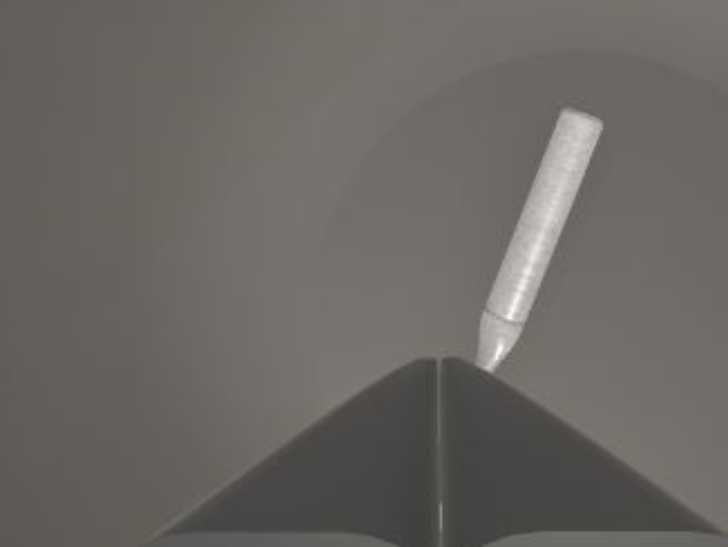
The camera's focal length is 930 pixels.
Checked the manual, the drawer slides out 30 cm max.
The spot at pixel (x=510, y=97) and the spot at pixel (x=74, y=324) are 6.9 cm apart.
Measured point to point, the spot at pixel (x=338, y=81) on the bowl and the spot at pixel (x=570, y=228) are 4.1 cm apart.
